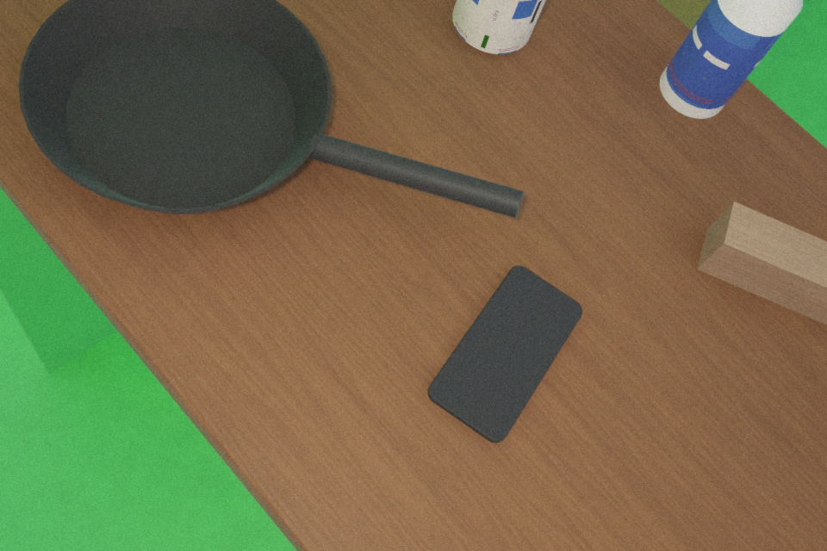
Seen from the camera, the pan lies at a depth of 724 mm.
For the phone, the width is 68 mm.
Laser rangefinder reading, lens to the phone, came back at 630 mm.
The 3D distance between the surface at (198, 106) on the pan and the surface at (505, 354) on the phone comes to 312 mm.
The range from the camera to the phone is 630 mm.
